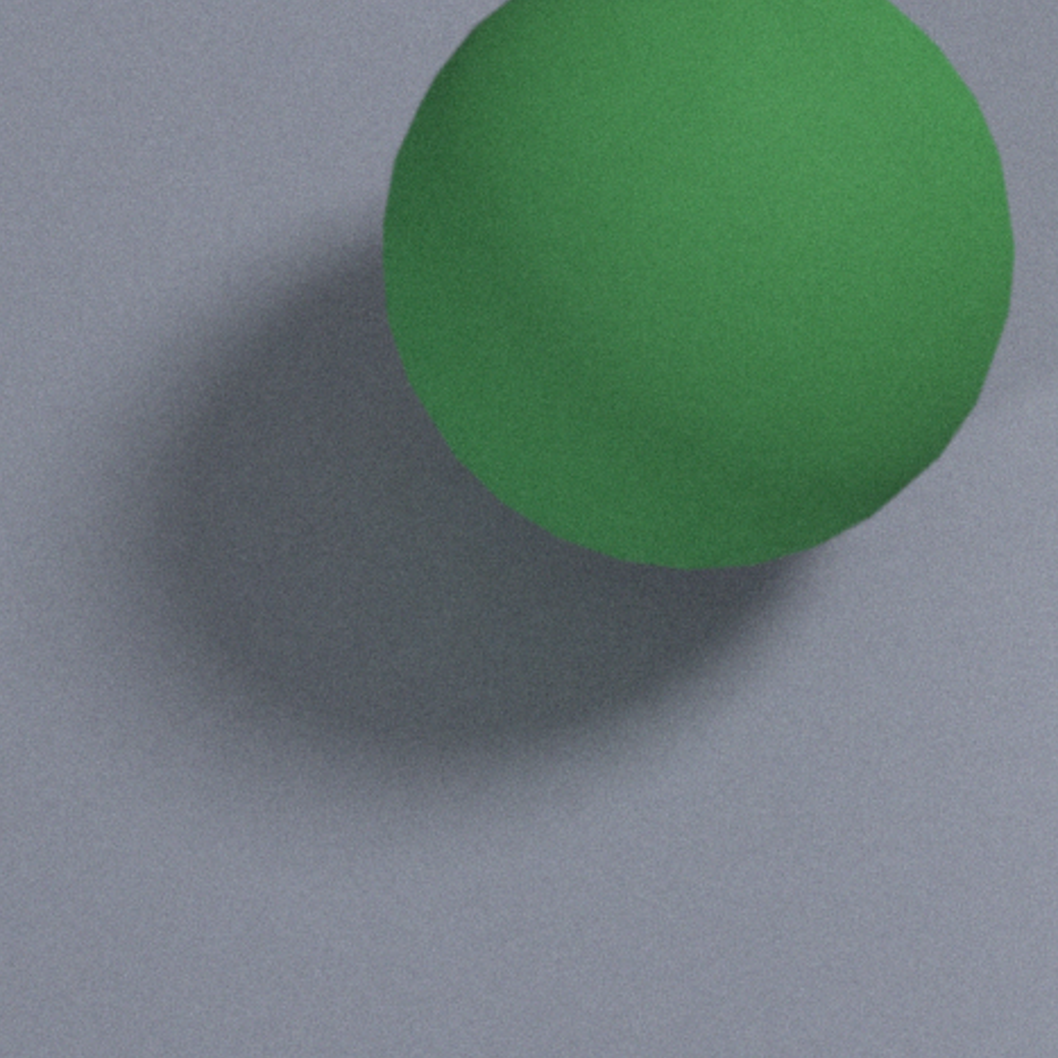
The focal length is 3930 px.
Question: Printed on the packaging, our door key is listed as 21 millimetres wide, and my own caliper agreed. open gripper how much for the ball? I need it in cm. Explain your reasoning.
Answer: Distance ≈ 34.4 cm
Opposite edges: (474, 28), (919, 474)
Apparent size = sqrt((919 - 474)^2 + (474 - 28)^2) = 630 px
Real size = distance * apparent size / focal length = 34.4 * 630 / 3930 = 5.5 cm
